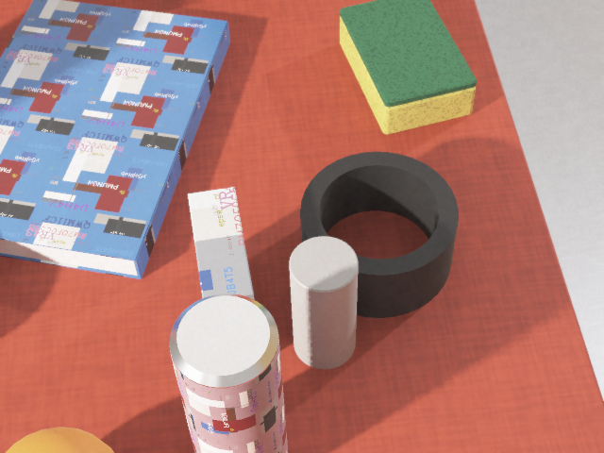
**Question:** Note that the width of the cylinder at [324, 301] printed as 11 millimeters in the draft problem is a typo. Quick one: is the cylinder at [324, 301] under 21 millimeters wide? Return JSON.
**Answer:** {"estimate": false}

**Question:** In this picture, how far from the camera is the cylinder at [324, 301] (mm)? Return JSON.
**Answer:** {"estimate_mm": 567}

